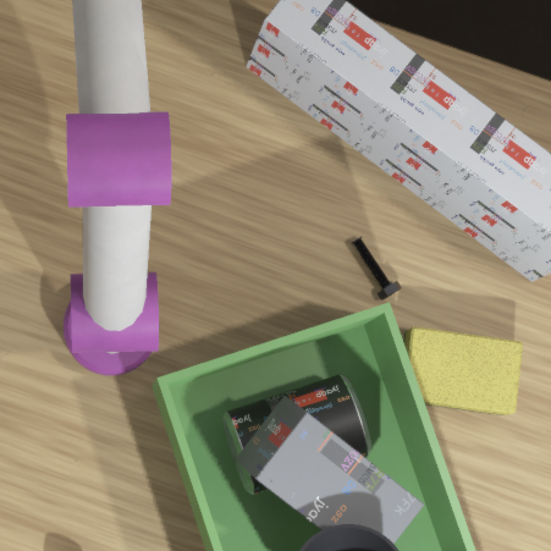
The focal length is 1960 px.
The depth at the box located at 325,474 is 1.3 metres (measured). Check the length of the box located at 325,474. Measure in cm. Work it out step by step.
Distance from the camera = 130.0 cm (from the question)
Opposite edges: (259, 428), (398, 537)
Span in pixels = √((398 - 259)² + (537 - 428)²) = 177 px
True span = distance from the camera · span in pixels / focal length = 130.0 · 177 / 1960 = 11.7 cm
